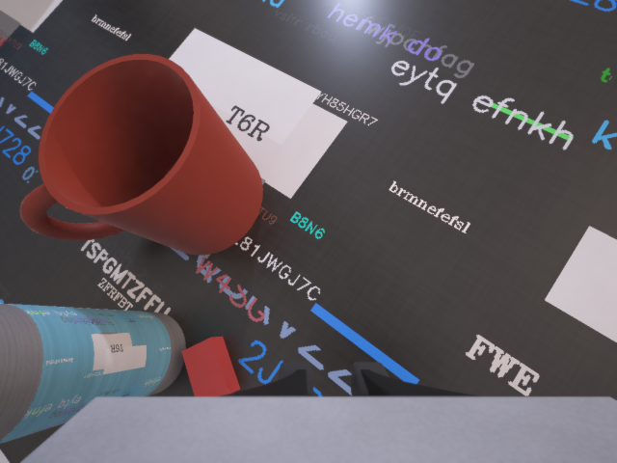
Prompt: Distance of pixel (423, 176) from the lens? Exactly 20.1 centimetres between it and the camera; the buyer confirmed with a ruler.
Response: 20.1 centimetres.

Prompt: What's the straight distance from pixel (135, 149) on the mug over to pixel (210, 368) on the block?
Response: 13.6 centimetres.

